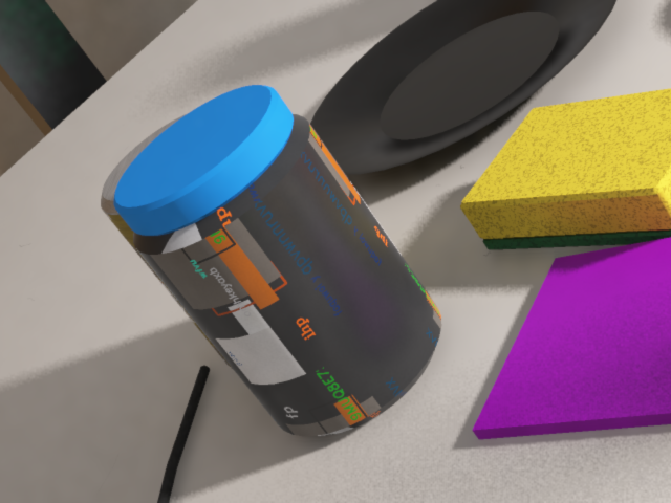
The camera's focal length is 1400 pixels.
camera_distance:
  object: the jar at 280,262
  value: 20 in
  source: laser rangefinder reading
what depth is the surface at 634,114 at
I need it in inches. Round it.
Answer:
22 in
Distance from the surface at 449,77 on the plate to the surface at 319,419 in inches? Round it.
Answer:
11 in
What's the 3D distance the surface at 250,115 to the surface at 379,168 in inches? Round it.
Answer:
7 in
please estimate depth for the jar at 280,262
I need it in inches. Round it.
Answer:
20 in
